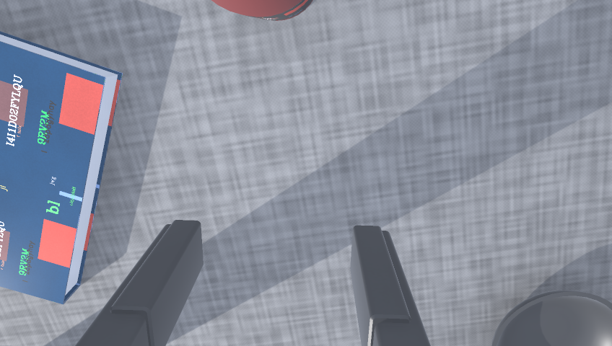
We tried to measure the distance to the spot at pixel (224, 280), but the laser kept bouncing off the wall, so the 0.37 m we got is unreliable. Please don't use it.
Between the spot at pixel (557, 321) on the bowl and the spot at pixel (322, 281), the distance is 0.156 m.
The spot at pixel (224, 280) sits 0.269 m from the camera.
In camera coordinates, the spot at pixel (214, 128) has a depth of 0.236 m.
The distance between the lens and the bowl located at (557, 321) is 0.271 m.
